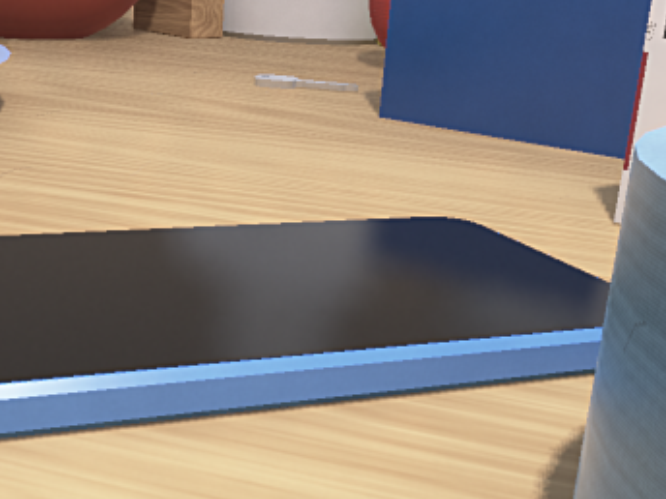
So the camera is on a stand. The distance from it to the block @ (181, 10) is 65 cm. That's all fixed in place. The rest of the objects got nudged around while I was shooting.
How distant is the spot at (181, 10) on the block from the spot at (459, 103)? about 30.1 cm
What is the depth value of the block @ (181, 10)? 65 cm
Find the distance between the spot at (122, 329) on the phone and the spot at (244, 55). about 44.5 cm
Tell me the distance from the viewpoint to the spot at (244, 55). about 58.6 cm
